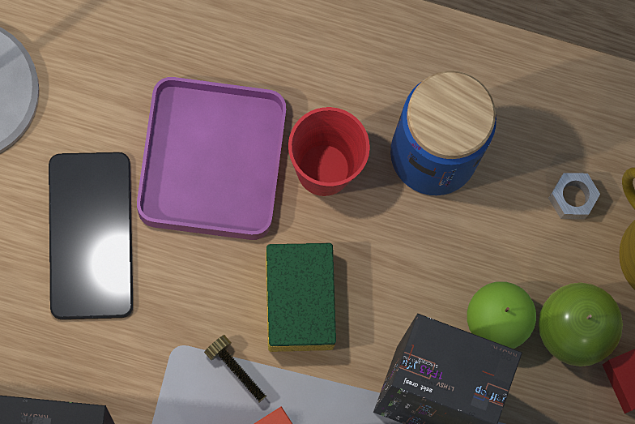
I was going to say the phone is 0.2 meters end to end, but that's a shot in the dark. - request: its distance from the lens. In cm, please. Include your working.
Actual size ≈ 15.1 cm
Edges: (89, 152), (91, 318)
Size in the image = sqrt((91 - 89)^2 + (318 - 152)^2) = 166 px
Focal length ≈ 1860 px
Distance = focal length * actual size / size in the image = 1860 * 15.1 / 166 = 169.2 cm
